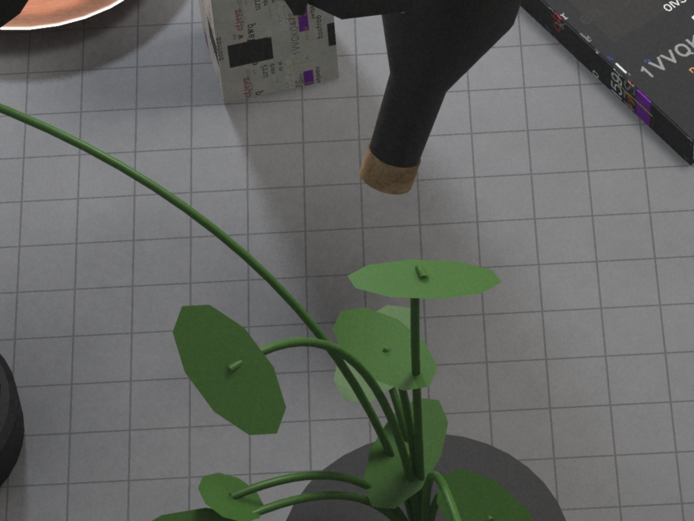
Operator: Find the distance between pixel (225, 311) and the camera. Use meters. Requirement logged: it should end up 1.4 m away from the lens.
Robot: 1.78 m
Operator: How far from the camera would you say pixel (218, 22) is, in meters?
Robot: 1.82 m
